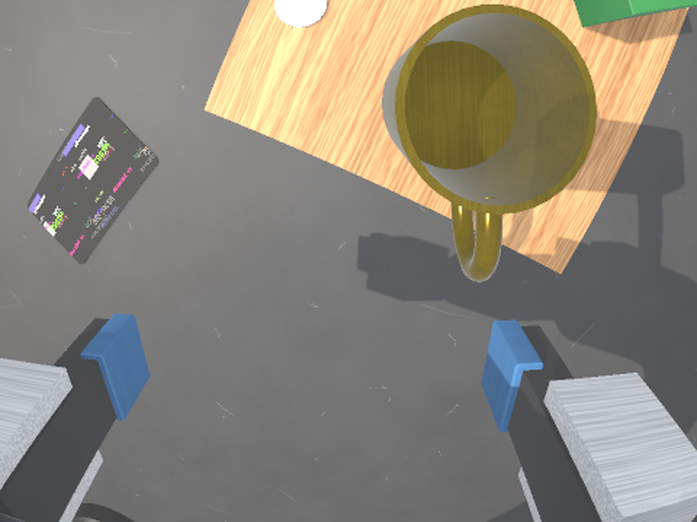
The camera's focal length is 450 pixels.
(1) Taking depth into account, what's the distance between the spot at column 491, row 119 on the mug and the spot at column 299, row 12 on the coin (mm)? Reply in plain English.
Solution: They're about 105mm apart.
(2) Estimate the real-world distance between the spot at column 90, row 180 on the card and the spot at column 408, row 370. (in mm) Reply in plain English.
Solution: I get 213mm.
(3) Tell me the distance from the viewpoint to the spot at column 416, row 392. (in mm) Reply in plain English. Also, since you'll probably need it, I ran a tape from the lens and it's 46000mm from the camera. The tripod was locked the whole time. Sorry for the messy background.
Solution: 46000mm can't be right. It looks like about 263mm.
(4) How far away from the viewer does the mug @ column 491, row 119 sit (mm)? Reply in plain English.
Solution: Its depth is about 202mm.
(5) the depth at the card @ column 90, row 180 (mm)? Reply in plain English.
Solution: Depth: 220mm.
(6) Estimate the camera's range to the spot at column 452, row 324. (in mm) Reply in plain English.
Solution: Looks like 246mm.
